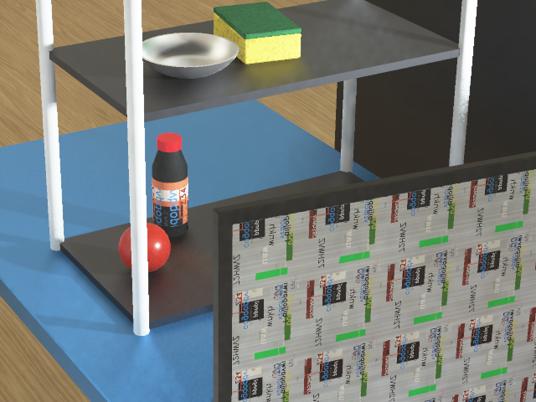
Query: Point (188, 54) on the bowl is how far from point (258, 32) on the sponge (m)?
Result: ~0.08 meters
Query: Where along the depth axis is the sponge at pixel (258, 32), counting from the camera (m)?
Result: ~1.56 meters
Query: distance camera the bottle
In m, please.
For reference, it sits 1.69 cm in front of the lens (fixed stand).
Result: About 1.69 meters, going by the photo. Is 1.69 cm a typo?
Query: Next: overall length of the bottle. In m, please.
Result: ~0.13 meters
